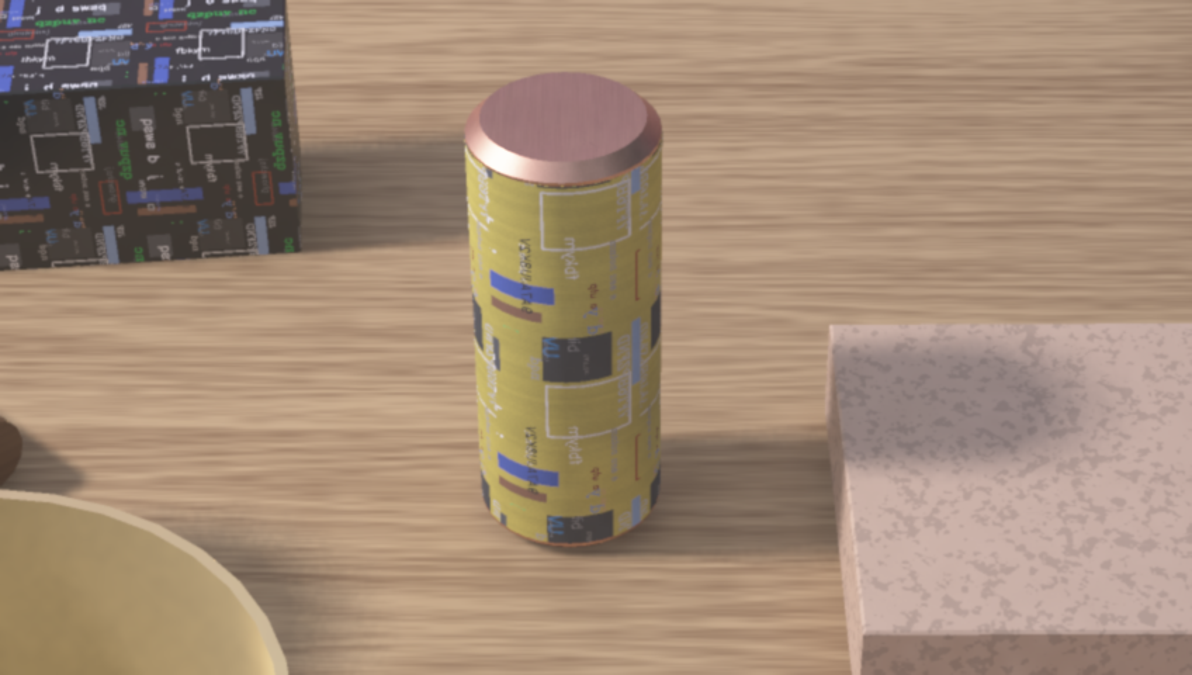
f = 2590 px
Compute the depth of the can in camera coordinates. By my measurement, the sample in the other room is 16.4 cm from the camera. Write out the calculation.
Real span ≈ 5.2 cm
Edge pixels: (473, 309), (661, 309)
Span in pixels = 661 - 473 = 188 px
Distance from the camera = focal length * real span / span in pixels = 2590 * 5.2 / 188 = 71.6 cm
